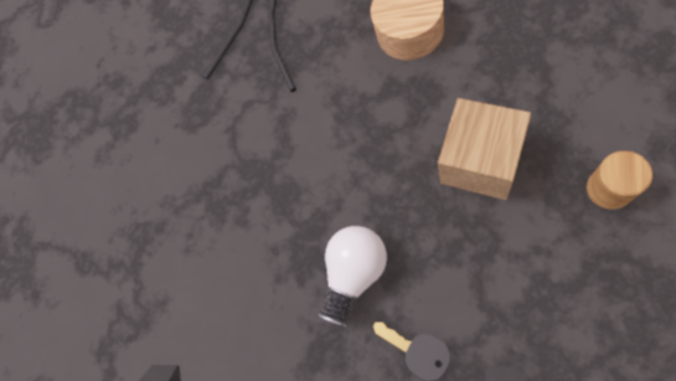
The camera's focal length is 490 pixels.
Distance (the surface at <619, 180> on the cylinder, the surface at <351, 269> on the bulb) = 14.2 cm
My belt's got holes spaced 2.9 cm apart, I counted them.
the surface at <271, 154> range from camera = 32.8 cm
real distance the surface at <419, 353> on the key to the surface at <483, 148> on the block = 11.6 cm
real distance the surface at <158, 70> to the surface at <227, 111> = 7.2 cm
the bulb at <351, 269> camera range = 26.2 cm
